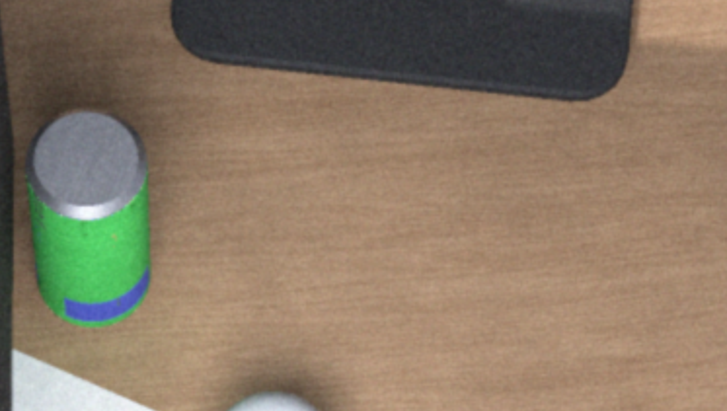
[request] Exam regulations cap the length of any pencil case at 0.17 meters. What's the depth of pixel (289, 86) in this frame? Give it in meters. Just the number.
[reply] 1.76
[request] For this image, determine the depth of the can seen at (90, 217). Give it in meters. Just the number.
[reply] 1.58
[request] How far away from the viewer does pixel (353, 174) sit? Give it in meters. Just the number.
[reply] 1.74
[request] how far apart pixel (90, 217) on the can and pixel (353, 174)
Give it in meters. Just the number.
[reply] 0.19
